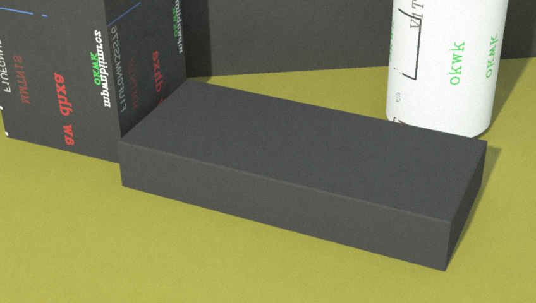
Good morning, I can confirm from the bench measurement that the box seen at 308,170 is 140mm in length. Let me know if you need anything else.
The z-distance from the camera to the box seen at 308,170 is 328mm.
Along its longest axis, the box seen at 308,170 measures 140mm.
